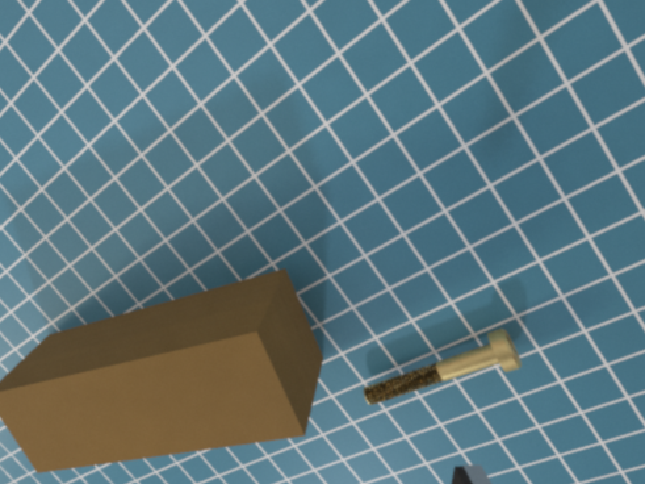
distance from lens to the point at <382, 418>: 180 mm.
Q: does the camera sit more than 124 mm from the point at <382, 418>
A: Yep
